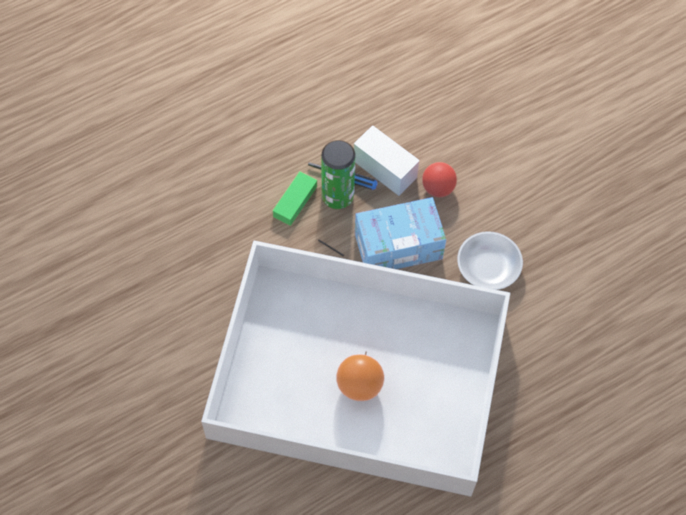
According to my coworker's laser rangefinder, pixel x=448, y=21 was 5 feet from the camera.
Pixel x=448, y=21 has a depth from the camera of 5 feet.
